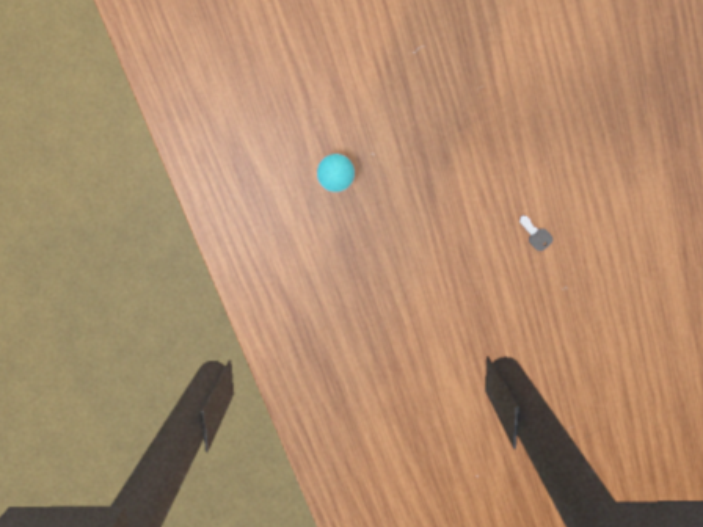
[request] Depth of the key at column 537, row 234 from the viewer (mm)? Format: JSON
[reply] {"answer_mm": 458}
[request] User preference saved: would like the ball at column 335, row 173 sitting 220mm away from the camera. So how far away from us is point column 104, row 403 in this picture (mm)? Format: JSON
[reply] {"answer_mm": 1466}
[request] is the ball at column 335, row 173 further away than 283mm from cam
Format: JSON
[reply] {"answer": true}
